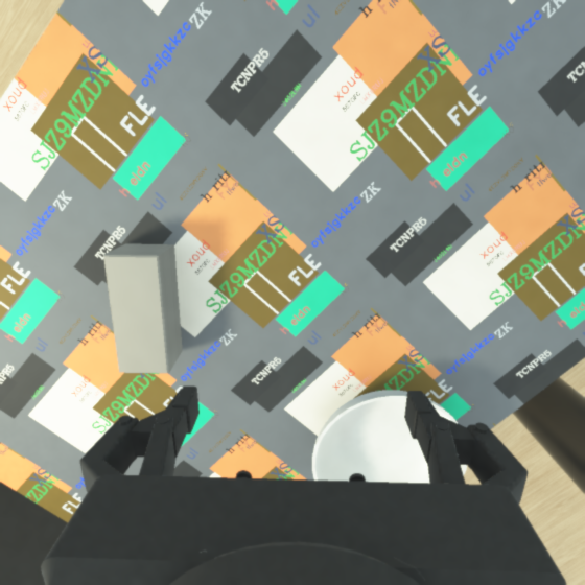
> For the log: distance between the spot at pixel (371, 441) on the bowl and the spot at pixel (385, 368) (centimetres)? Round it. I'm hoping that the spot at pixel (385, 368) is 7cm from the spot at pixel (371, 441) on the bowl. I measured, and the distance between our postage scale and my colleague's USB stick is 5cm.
9cm.
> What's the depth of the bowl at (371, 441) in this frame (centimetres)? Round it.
43cm.
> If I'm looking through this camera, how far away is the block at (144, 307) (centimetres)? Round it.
34cm.
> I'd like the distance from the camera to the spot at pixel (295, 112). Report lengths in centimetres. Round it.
33cm.
